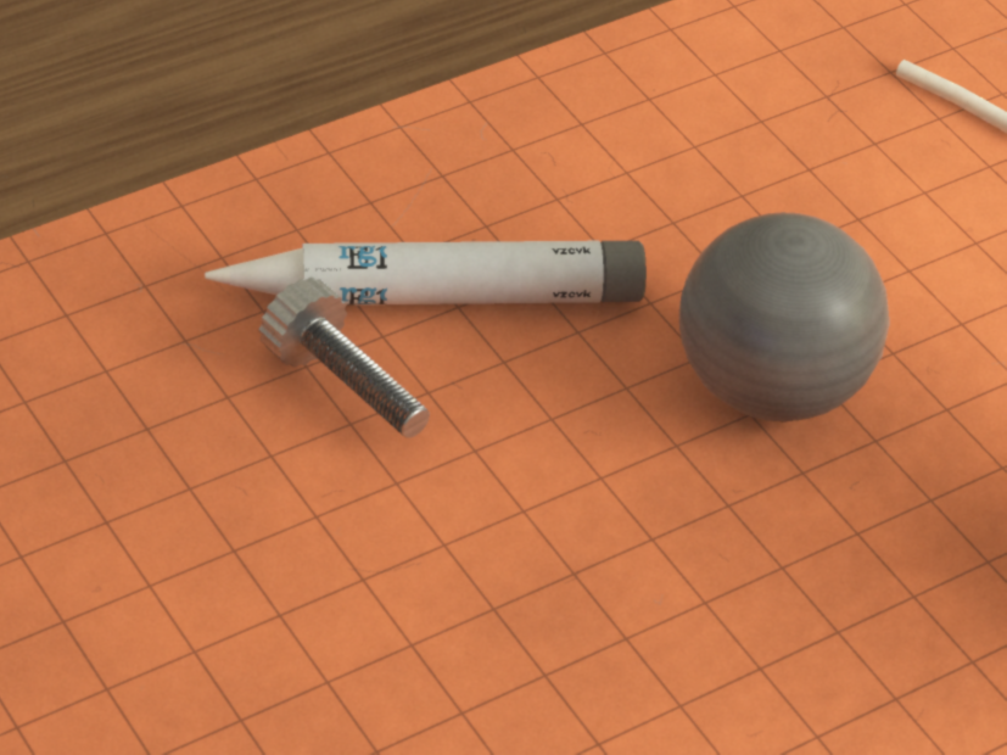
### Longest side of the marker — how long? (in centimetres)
12.4 cm.

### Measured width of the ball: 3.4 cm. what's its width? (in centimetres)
3.4 cm.

